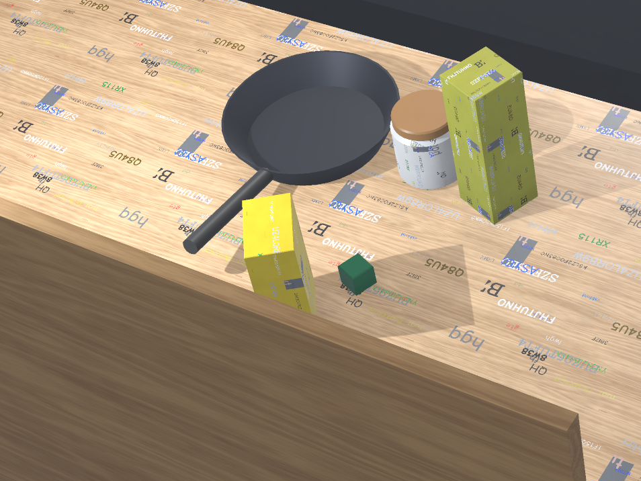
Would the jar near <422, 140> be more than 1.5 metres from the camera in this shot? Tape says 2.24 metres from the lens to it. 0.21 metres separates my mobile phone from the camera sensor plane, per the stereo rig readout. yes
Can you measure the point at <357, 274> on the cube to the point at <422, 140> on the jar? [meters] 0.19 metres
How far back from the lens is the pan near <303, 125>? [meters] 2.43 metres
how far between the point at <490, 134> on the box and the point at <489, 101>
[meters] 0.05 metres
